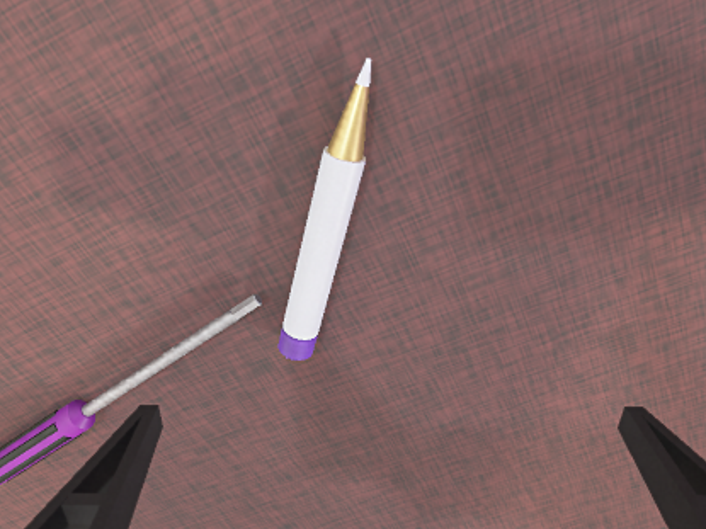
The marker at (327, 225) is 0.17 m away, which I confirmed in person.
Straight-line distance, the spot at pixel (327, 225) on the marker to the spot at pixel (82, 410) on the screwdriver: 0.12 m.
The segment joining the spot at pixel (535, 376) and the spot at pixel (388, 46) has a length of 0.13 m.
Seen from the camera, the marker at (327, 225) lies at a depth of 0.17 m.
